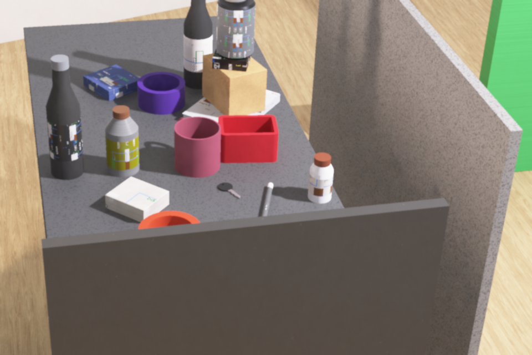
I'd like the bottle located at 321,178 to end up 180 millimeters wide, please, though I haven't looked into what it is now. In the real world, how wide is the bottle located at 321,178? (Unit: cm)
Roughly 4 cm.
